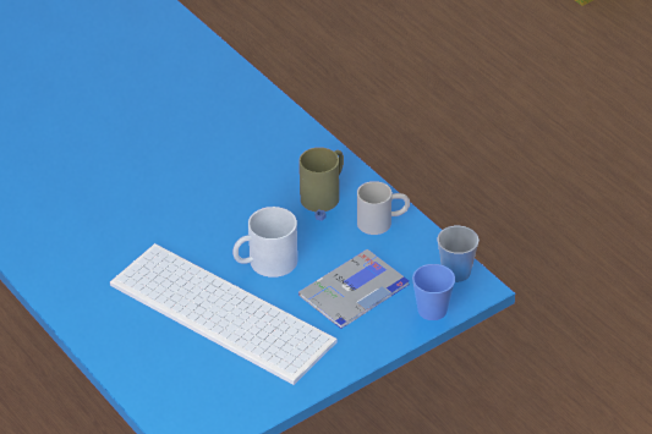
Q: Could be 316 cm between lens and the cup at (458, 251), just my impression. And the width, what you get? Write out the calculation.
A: Depth ≈ 354.0 cm
Endpoints: (439, 254), (475, 254)
Span in the image = 475 - 439 = 36 px
Focal length ≈ 1900 px
Actual span = depth × span in the image / focal length = 354.0 × 36 / 1900 = 6.7 cm
